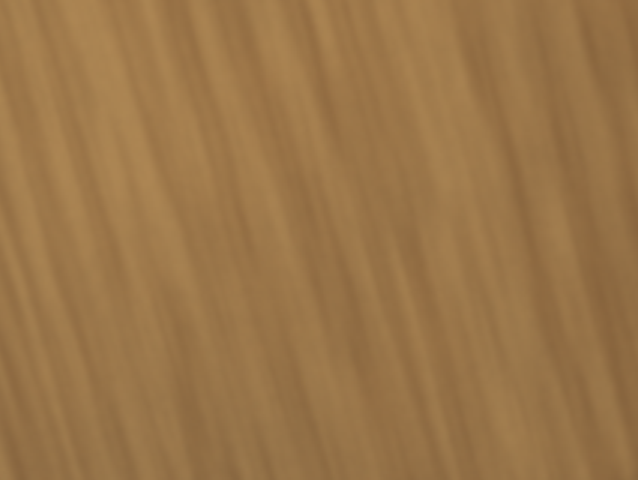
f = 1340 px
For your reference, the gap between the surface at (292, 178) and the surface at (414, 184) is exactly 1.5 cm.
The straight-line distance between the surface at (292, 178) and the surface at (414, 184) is 1.5 cm.
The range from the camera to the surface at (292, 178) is 16.6 cm.
